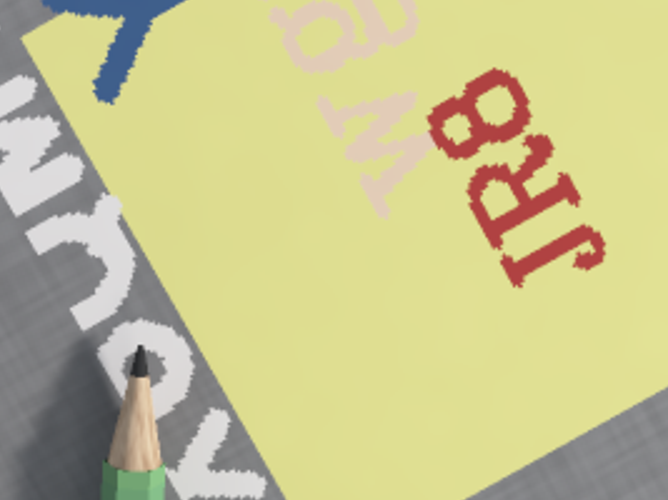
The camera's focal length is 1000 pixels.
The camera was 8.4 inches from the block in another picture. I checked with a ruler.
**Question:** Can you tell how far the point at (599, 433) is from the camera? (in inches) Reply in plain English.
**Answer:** 6.5 inches from the camera.

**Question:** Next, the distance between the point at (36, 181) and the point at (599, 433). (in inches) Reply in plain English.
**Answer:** The distance is about 3.7 inches.

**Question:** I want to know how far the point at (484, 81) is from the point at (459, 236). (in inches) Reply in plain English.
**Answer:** The distance is about 0.9 inches.

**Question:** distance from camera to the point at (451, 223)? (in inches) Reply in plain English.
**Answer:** The camera is 6.2 inches from the point at (451, 223).

